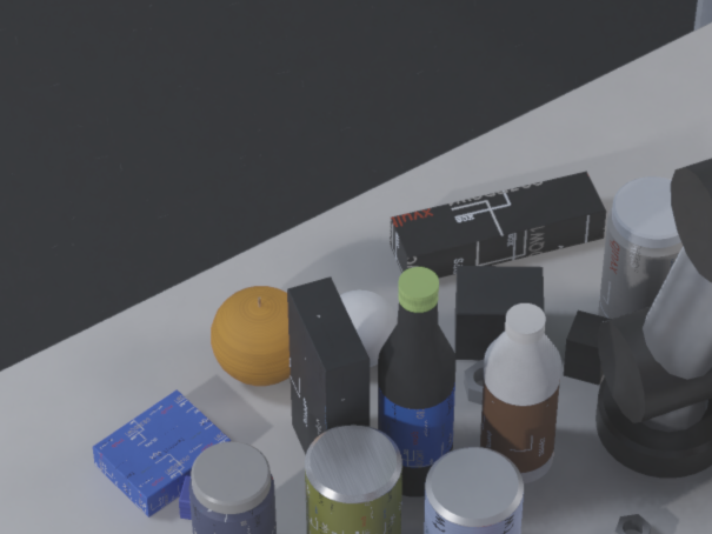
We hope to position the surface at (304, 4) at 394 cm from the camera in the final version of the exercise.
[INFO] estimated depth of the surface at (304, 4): 383 cm
